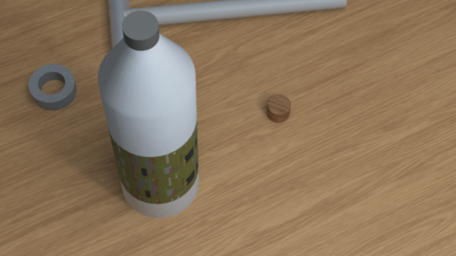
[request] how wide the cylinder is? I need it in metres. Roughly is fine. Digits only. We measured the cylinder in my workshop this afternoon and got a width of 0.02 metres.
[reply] 0.02
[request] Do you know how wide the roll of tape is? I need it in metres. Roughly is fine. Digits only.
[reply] 0.04
